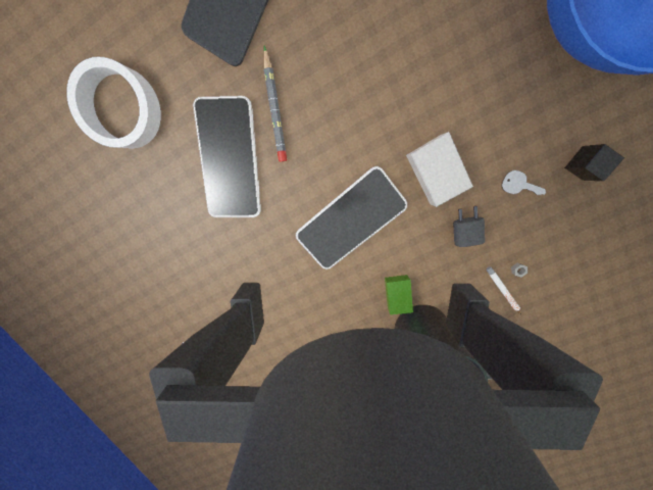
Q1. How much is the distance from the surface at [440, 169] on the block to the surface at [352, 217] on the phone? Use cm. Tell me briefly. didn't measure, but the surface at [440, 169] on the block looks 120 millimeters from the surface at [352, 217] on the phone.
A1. Close to 11.9 cm.

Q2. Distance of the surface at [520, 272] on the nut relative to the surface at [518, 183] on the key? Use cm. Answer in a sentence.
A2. I'd say 12.3 cm.

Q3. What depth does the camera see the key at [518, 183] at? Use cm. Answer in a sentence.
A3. That's 33.2 cm.

